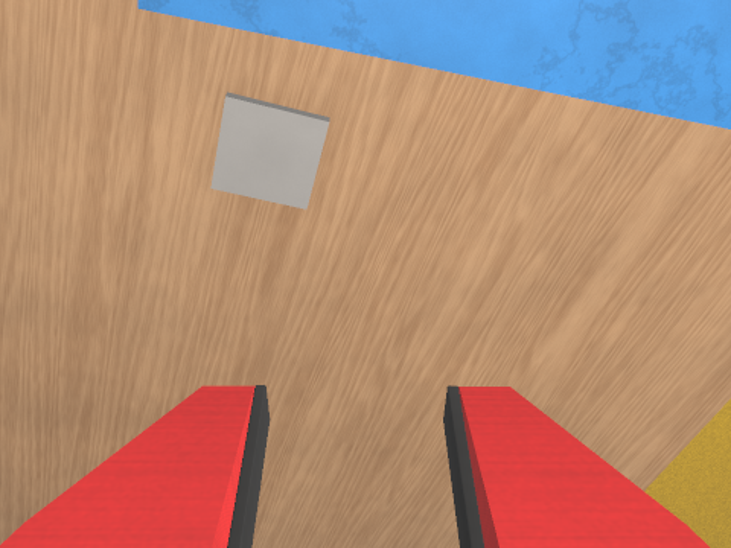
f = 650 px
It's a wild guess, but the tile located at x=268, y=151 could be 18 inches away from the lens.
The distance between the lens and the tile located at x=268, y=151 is 13.5 inches.
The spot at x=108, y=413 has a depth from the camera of 18.2 inches.
